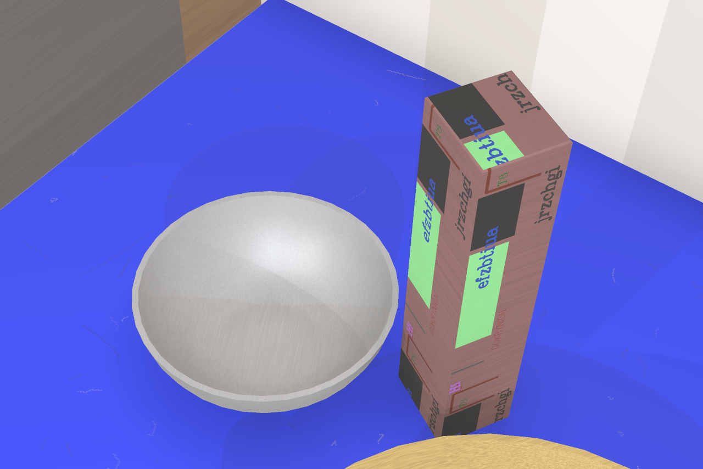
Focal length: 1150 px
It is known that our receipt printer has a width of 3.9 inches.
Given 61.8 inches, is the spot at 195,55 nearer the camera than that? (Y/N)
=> N.
